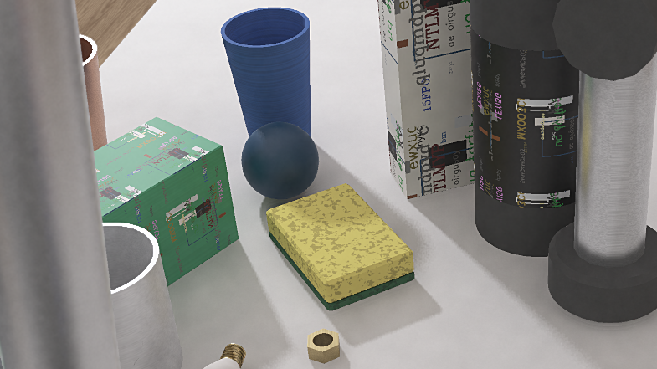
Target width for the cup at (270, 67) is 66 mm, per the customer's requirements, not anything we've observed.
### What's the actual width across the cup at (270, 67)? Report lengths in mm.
Probably around 57 mm.

